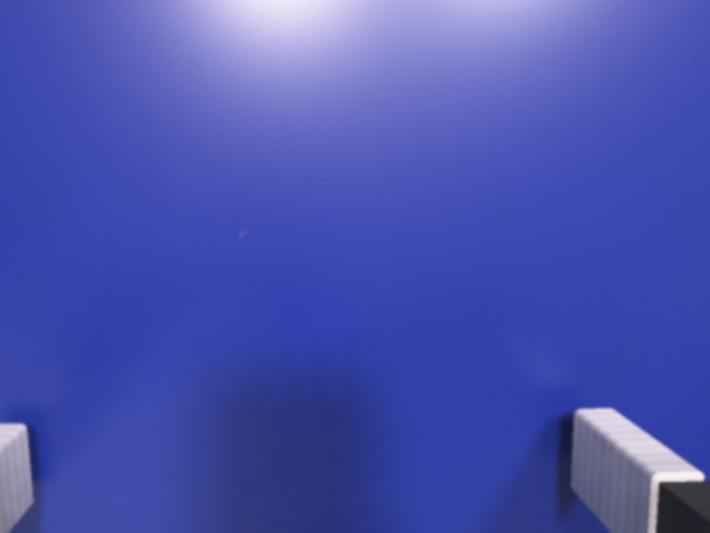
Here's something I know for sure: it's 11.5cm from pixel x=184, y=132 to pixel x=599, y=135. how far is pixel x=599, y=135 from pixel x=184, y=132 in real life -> It's 11.5cm.
